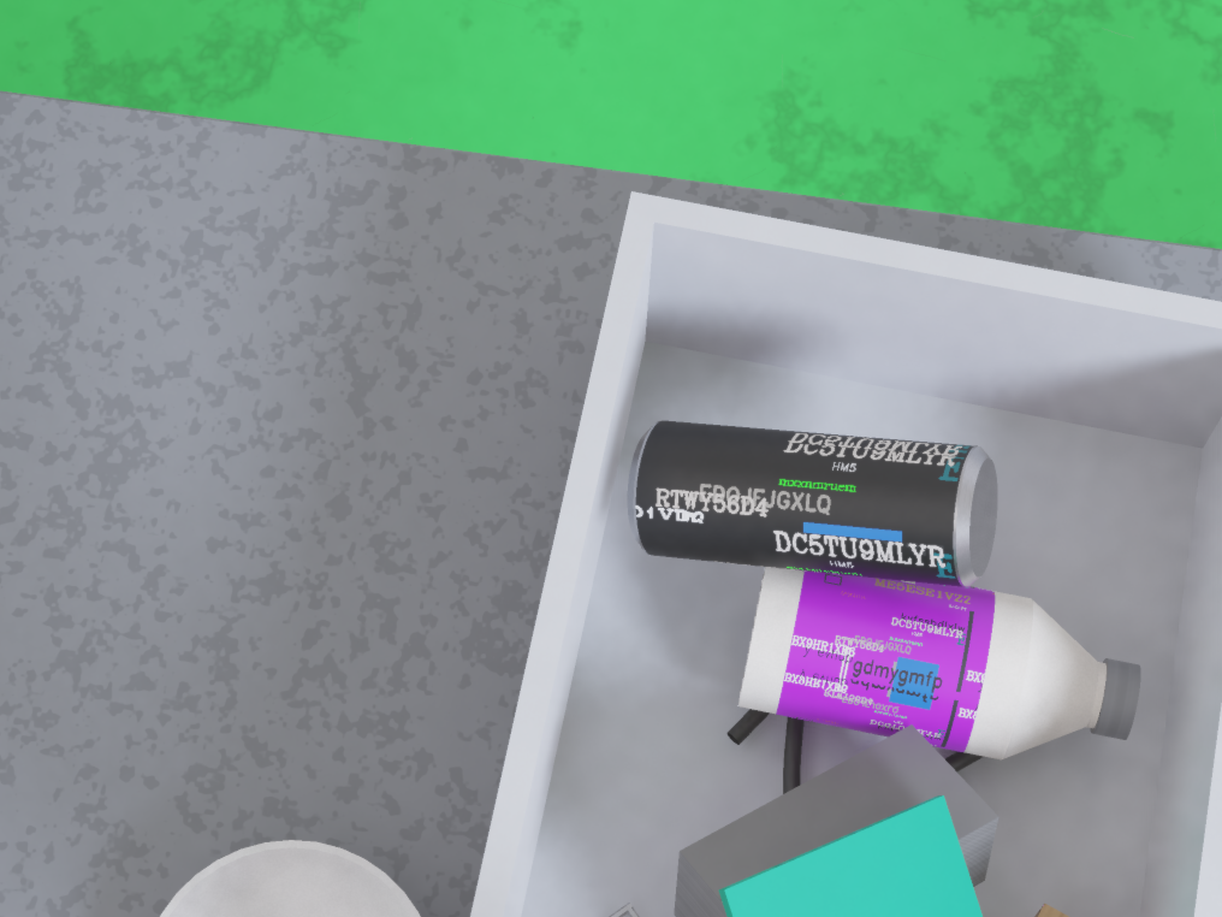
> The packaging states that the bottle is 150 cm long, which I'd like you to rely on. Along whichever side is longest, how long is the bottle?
150 cm can't be right. It looks like about 152mm.
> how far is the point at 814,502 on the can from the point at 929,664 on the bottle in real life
81mm.
